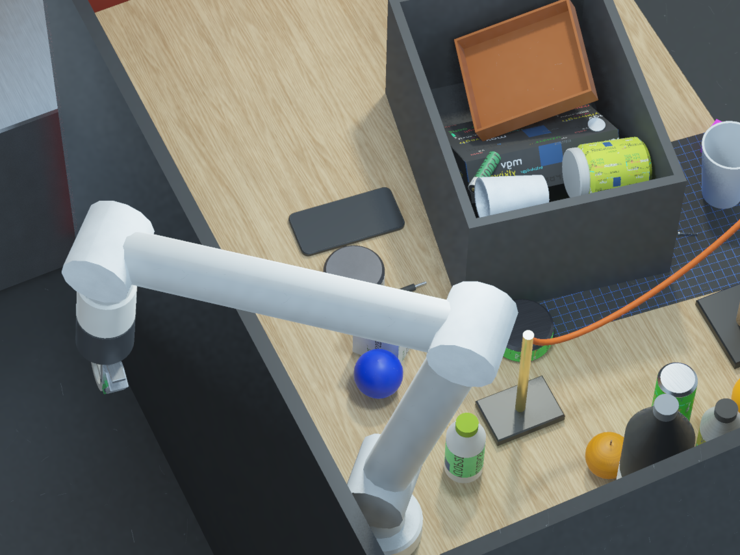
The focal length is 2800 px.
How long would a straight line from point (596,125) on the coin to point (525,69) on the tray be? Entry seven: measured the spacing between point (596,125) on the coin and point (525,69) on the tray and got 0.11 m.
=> The answer is 0.11 m.
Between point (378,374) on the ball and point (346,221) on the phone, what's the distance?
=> Straight line: 0.24 m.
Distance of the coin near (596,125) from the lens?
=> That's 3.2 m.
